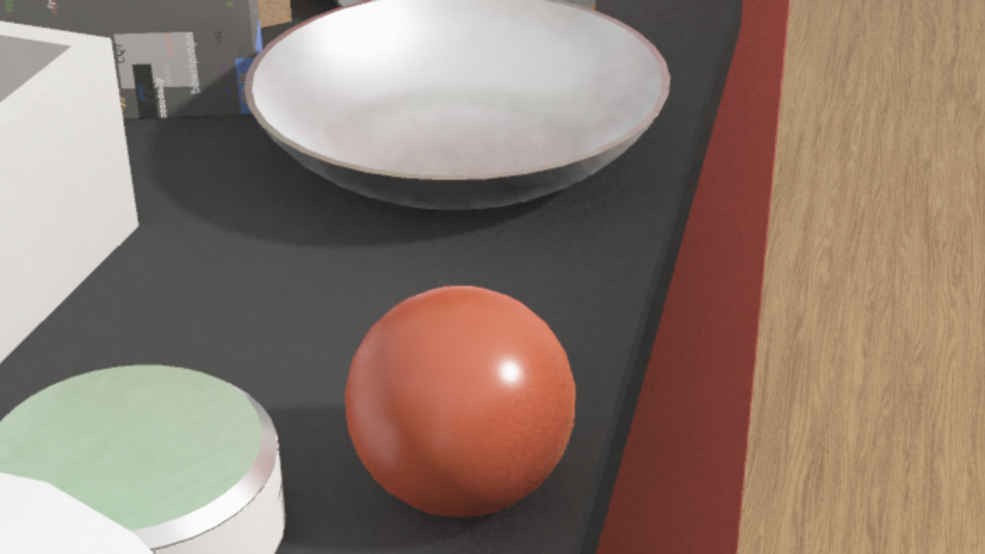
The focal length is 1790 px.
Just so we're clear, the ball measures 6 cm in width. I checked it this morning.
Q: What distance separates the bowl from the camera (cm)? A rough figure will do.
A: 68 cm
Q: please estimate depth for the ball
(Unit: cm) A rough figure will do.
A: 45 cm
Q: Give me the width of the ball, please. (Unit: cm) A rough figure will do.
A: 6 cm
